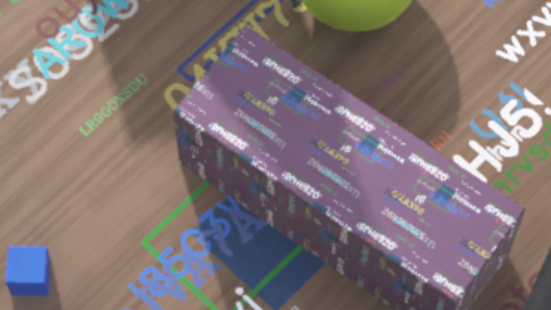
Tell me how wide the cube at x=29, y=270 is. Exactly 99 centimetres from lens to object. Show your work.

Distance from the camera ≈ 99.0 cm (from the question)
Edges: (6, 270), (49, 271)
Size in pixels = √((49 - 6)² + (271 - 270)²) = 43 px
Focal length ≈ 1720 px
Physical size = distance from the camera · size in pixels / focal length = 99.0 · 43 / 1720 = 2.5 cm
